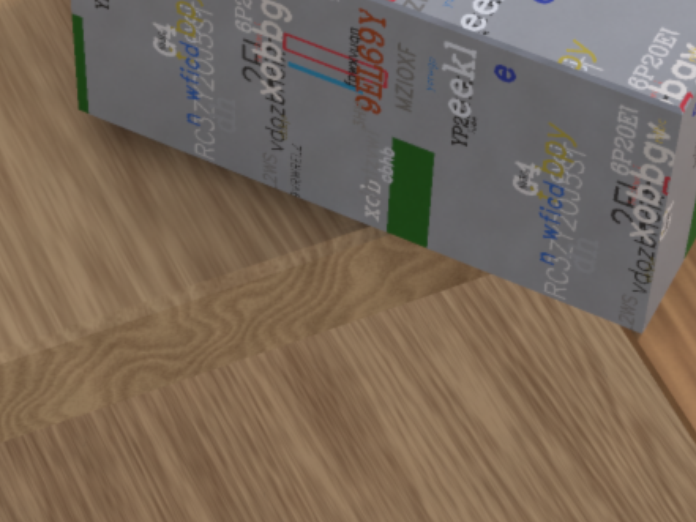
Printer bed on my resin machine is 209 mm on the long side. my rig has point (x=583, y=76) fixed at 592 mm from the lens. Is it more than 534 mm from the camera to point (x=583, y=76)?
Yes.

